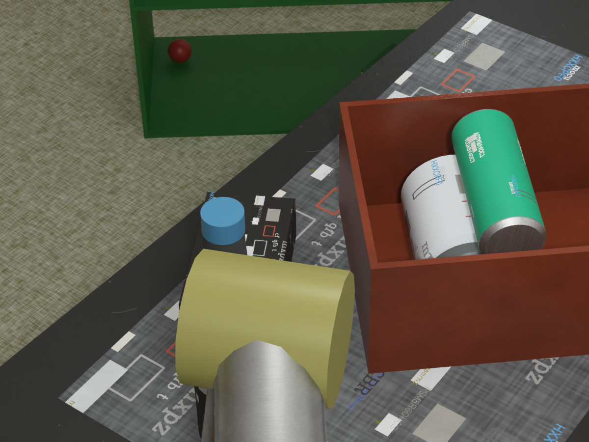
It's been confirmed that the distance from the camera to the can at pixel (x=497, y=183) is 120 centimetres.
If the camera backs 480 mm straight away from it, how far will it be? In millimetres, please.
1680 mm.
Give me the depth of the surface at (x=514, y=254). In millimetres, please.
1165 mm.
